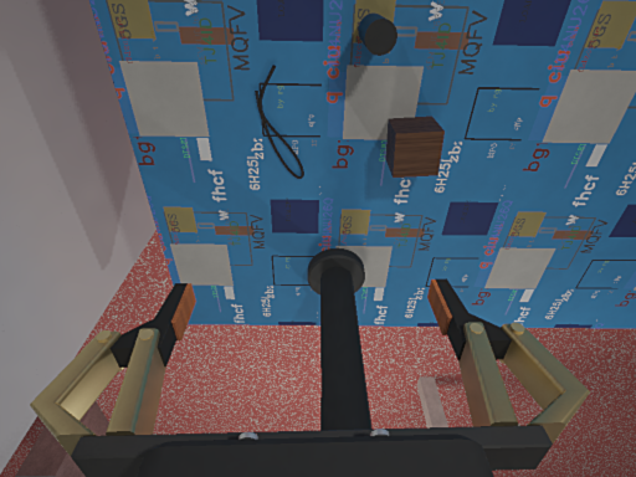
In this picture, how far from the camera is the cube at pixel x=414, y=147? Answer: 0.397 m
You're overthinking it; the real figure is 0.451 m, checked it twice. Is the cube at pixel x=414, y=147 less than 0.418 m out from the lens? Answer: no
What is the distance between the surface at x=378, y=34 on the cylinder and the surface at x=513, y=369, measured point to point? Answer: 0.343 m
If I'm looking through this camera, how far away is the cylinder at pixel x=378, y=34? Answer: 0.367 m
